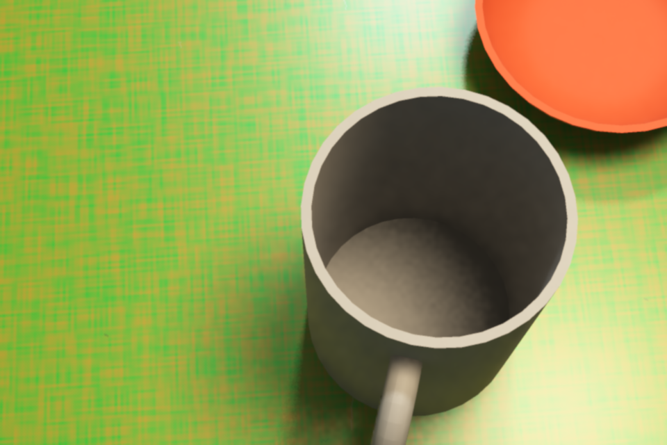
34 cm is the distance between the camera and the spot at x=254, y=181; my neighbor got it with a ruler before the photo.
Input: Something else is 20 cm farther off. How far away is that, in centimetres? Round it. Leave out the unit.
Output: 54
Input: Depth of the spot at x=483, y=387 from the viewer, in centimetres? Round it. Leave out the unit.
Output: 31
